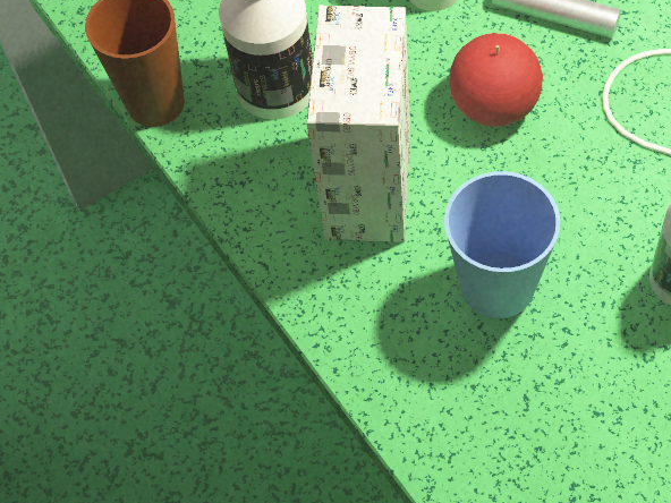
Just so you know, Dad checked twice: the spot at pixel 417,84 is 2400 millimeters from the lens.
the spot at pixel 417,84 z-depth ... 2400 millimeters.
